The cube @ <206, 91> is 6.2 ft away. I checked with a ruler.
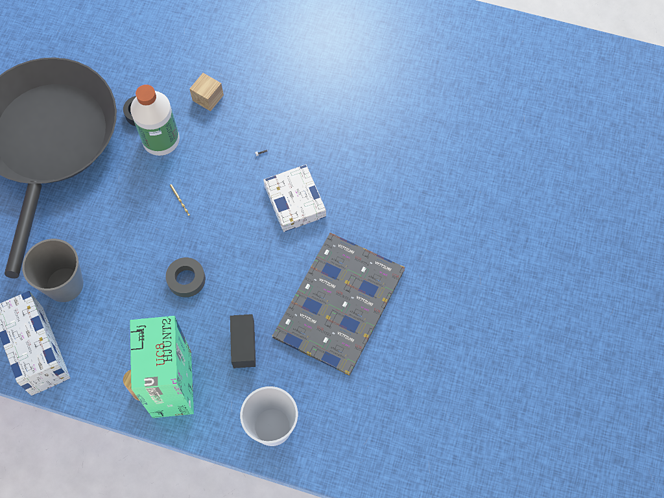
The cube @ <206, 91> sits 6.2 ft from the camera.
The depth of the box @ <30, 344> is 5.4 ft.
